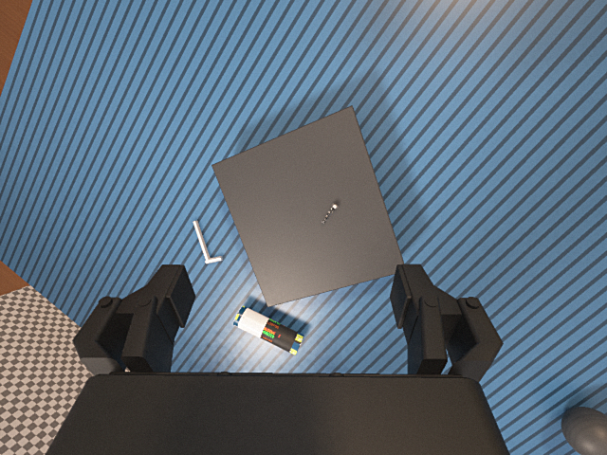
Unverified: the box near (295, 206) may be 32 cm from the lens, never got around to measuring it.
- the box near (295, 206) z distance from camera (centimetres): 25
